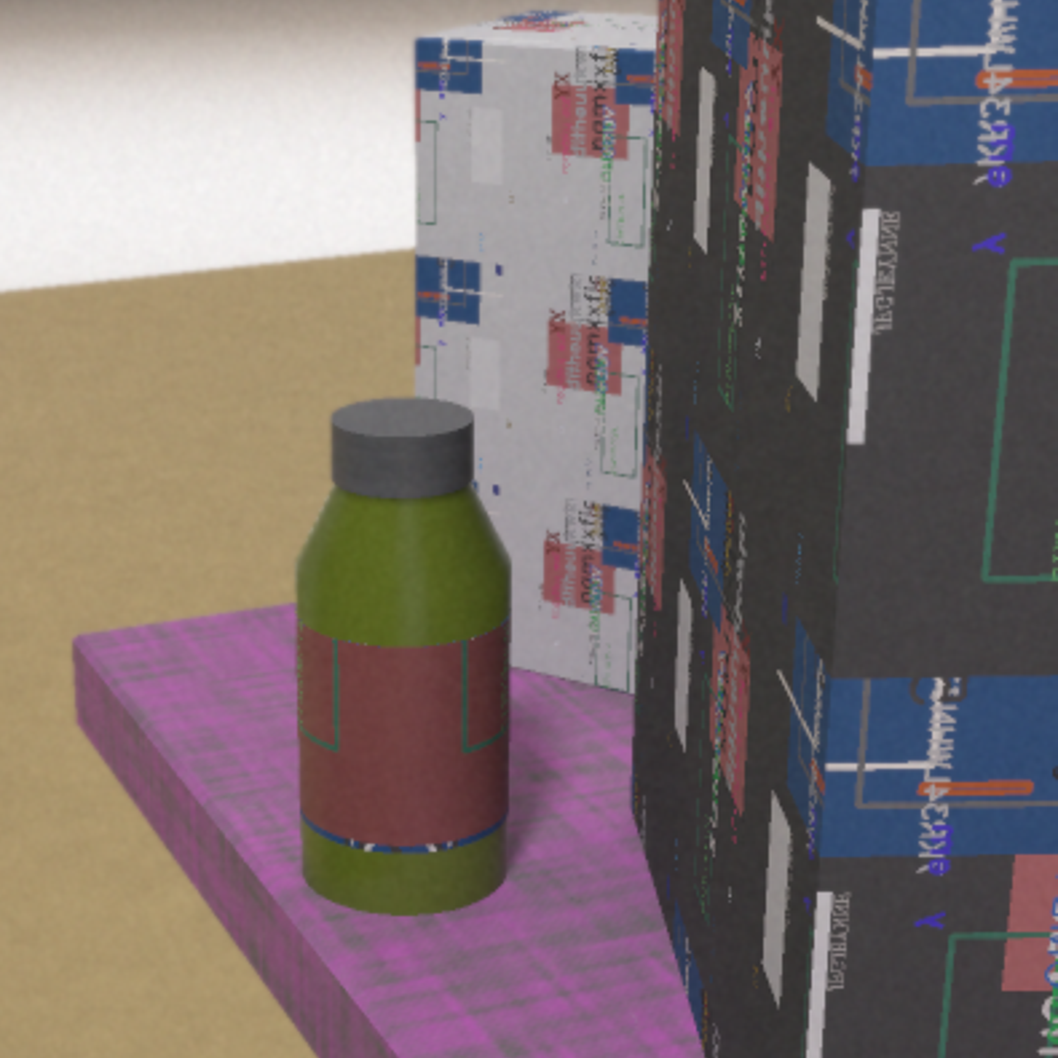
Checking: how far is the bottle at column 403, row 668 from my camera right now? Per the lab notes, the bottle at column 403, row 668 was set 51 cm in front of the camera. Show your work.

Depth = 51.0 cm (given)
There's nothing to calculate: the depth is 51.0 cm.
